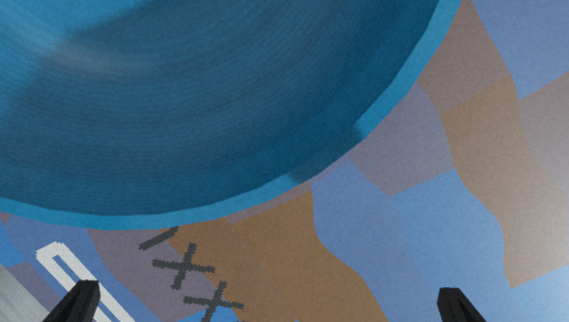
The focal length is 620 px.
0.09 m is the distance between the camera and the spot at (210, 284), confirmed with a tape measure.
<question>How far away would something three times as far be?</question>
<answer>0.27 m</answer>
